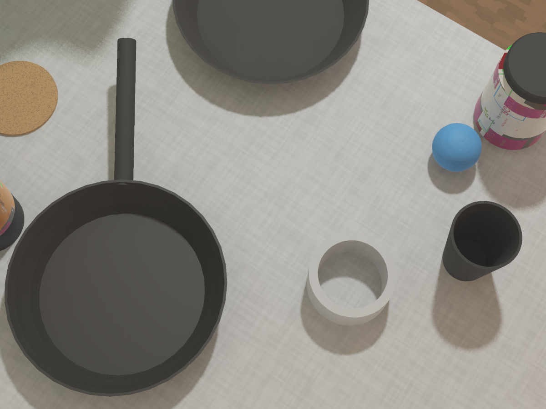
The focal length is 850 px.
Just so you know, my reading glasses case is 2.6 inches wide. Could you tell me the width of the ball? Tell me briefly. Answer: The ball: about 2.2 inches.
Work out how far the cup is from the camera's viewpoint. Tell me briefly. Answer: 38 inches from the camera.
